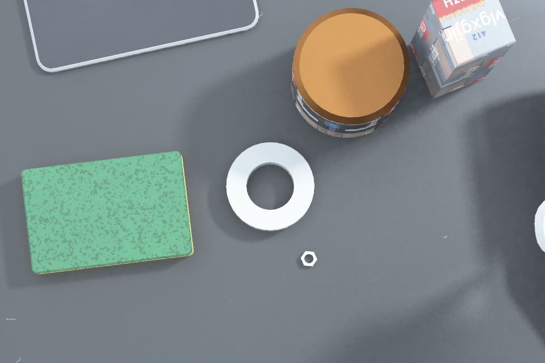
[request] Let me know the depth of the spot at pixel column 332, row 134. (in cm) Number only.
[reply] 144
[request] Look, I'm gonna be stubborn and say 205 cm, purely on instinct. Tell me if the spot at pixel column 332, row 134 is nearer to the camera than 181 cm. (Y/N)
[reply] Y
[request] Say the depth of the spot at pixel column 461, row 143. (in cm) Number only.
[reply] 145
